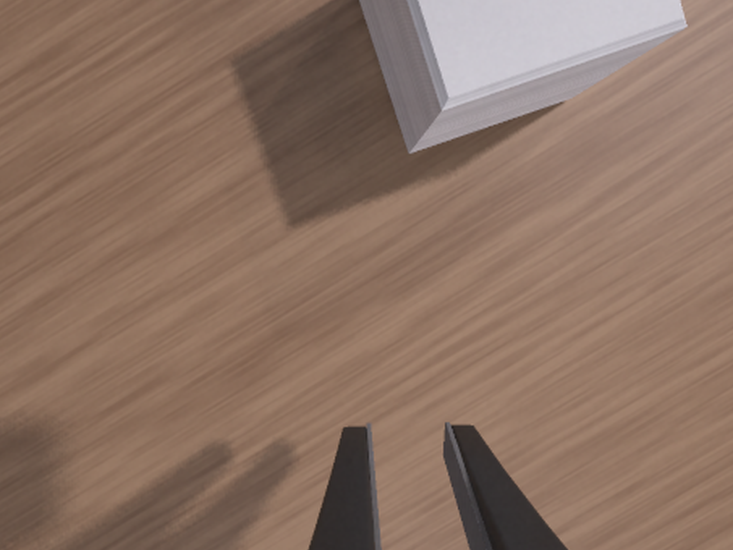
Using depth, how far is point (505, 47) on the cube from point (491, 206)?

Approximately 51 millimetres.

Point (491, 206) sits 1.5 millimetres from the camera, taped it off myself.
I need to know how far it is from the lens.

It looks closer to 126 millimetres, so I'd double-check that 1.5 millimetres.

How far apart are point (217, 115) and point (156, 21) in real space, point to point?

Approximately 27 millimetres.

